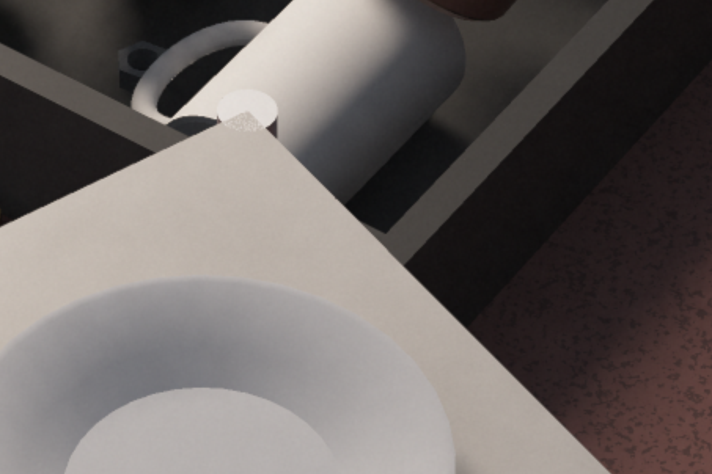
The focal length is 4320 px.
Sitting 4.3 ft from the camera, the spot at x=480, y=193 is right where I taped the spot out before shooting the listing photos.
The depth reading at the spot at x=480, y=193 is 4.3 ft.
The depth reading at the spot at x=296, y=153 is 4.4 ft.
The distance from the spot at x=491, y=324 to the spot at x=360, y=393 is 0.9 ft.
